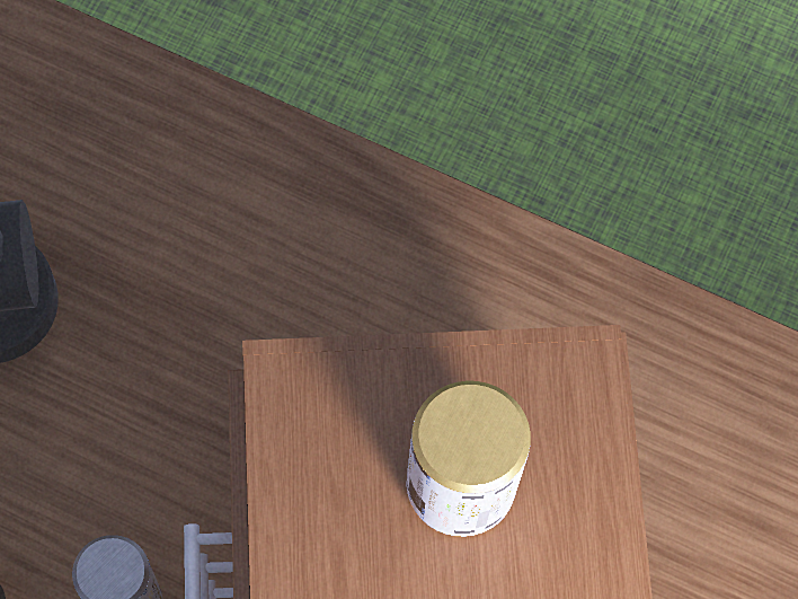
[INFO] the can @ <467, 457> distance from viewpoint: 1092 mm
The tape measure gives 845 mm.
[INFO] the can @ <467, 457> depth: 845 mm
